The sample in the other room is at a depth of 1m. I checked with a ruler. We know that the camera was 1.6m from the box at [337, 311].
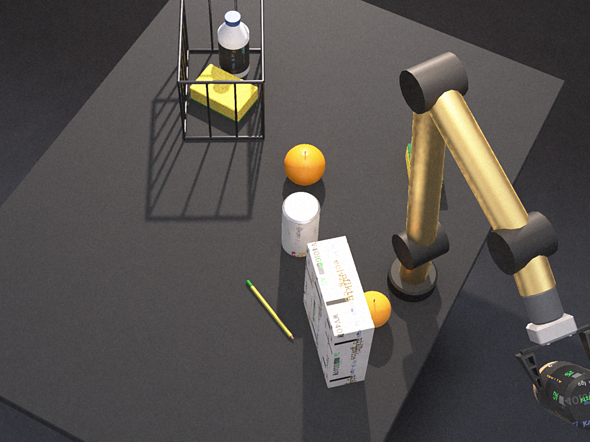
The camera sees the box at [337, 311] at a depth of 1.6m.
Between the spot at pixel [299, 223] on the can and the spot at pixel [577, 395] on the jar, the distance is 0.58m.
